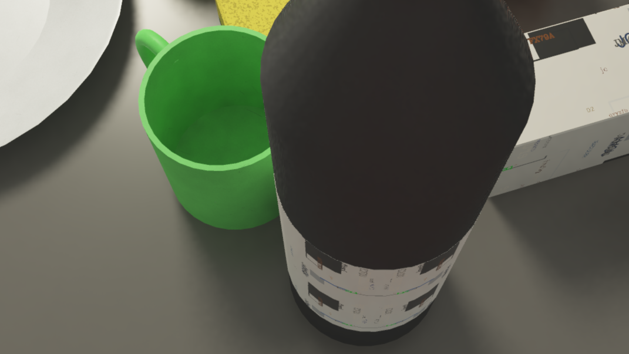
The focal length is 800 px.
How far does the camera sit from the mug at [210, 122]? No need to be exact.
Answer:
around 20 in
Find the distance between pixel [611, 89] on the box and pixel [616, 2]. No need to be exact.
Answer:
around 5 in
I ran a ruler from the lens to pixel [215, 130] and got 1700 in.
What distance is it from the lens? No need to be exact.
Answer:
About 20 in, going by the photo. Is 1700 in a typo?
